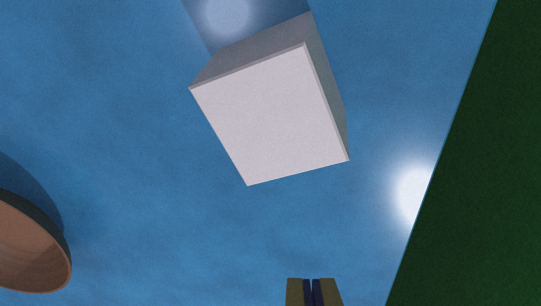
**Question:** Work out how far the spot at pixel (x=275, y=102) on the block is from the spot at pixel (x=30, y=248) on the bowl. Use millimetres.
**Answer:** 365 mm

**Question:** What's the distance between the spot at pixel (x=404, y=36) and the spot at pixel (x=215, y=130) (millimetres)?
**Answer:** 122 mm

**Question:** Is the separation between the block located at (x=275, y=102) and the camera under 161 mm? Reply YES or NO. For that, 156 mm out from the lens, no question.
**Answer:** YES

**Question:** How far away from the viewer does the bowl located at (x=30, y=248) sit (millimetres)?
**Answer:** 354 mm

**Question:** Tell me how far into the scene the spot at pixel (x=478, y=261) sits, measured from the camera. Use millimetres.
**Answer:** 386 mm

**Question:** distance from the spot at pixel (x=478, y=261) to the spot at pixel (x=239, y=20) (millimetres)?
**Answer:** 376 mm

